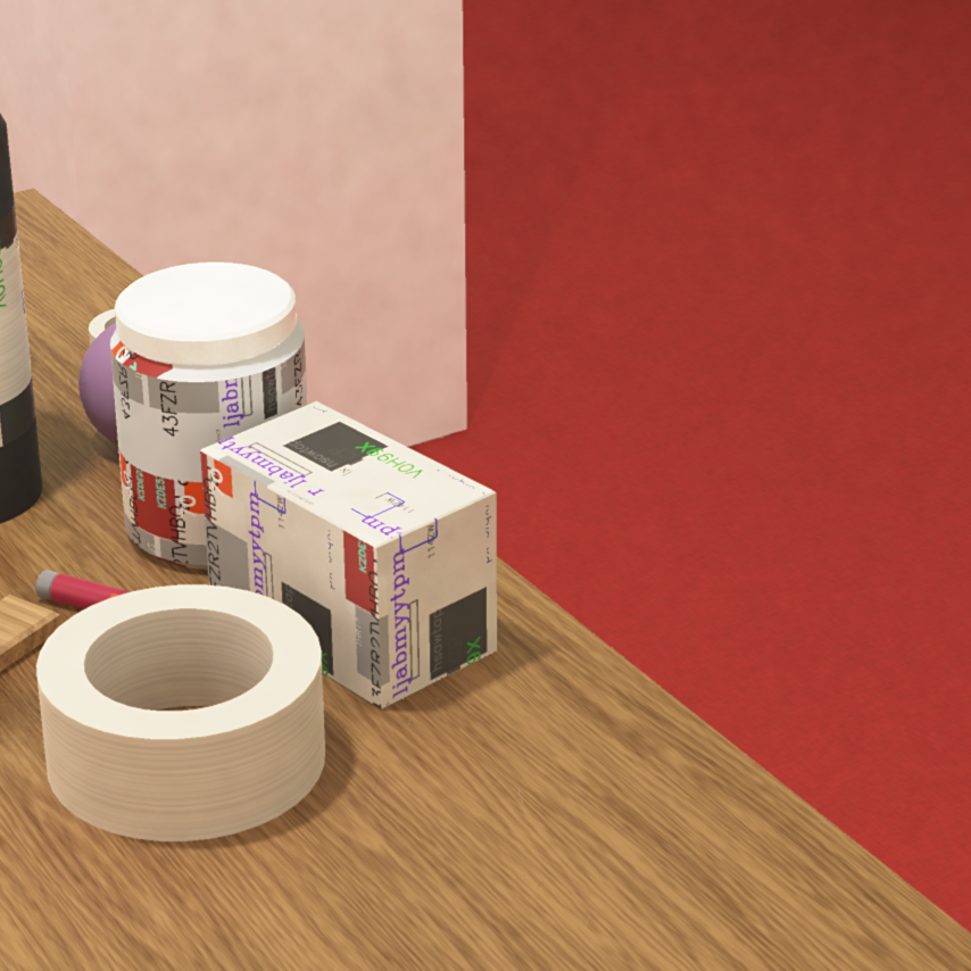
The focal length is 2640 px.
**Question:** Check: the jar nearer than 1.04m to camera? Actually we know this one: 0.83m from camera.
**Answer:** yep

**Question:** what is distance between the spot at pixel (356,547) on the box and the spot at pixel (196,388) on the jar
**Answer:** The 3D distance between the spot at pixel (356,547) on the box and the spot at pixel (196,388) on the jar comes to 0.09m.

